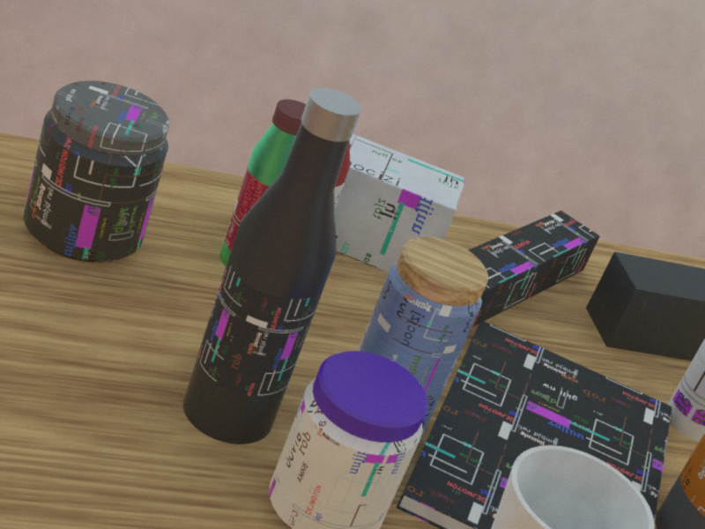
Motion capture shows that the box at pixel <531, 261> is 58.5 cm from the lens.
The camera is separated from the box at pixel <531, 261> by 58.5 cm.
